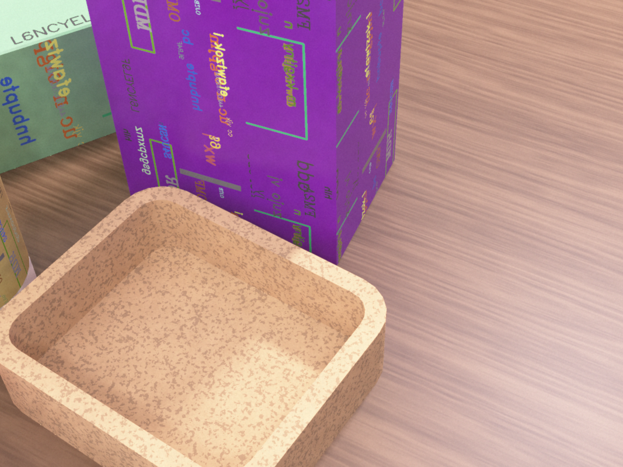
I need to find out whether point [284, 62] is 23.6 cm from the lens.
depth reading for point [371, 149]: 37.1 cm
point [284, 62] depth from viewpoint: 30.9 cm
